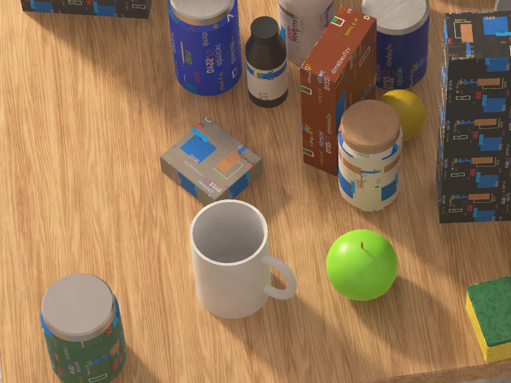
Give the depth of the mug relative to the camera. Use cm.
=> 227 cm.
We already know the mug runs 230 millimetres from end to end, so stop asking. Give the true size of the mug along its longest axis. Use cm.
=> 23 cm.
